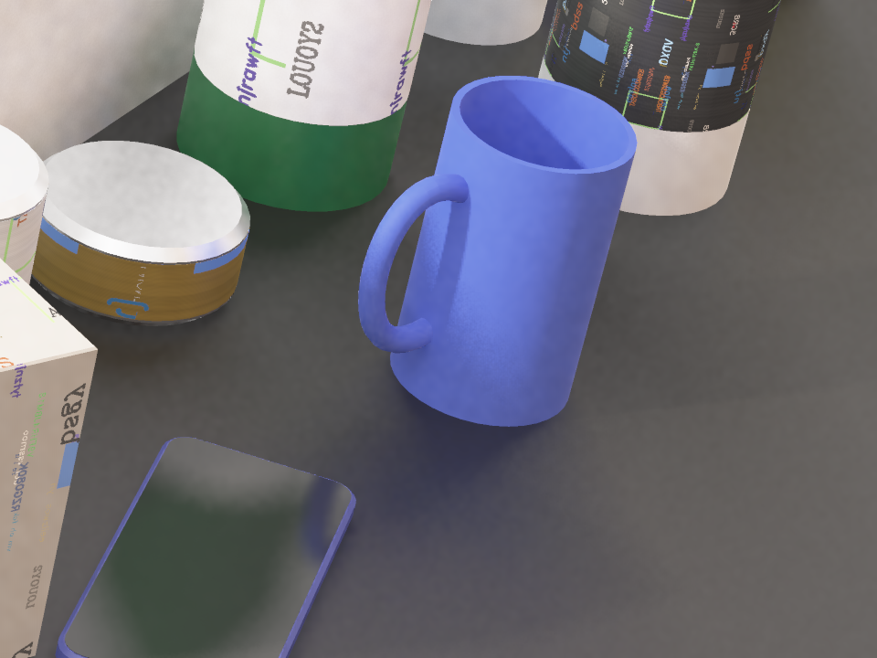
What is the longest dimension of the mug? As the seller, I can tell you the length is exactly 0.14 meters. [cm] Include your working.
Actual span = 14.0 cm, as given
Answer: 14.0 cm
